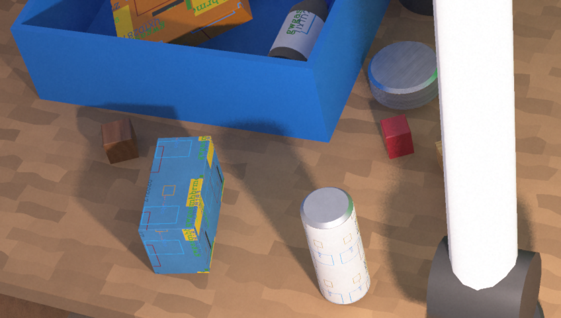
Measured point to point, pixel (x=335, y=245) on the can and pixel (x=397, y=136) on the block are 22 centimeters apart.
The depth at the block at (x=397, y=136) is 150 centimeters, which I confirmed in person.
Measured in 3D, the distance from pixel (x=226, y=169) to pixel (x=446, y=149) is 43 centimeters.
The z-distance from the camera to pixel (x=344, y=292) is 139 centimeters.
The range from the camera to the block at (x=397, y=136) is 150 centimeters.
